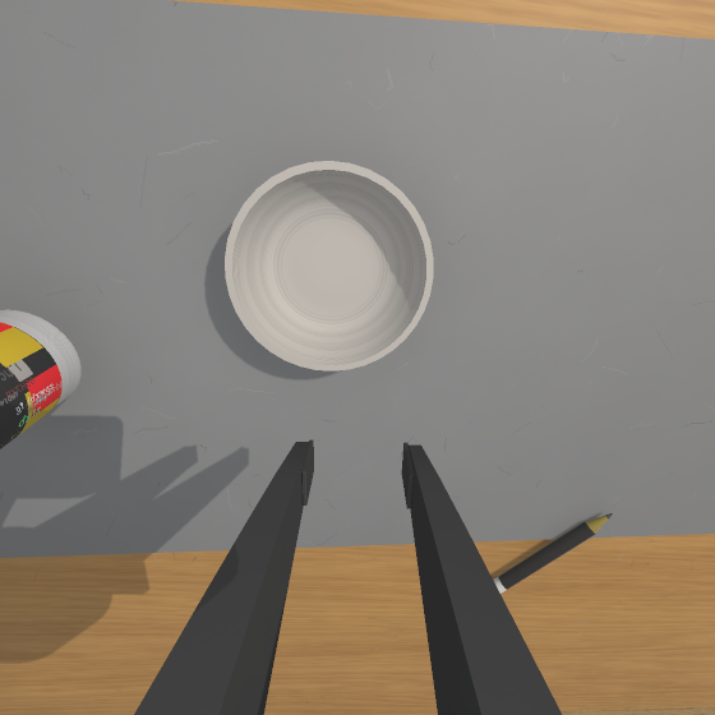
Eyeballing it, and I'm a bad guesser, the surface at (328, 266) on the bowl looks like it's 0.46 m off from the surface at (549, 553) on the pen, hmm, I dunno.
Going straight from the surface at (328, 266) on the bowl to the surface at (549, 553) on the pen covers 0.24 m.
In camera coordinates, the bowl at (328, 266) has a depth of 0.17 m.
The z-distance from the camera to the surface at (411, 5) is 0.14 m.
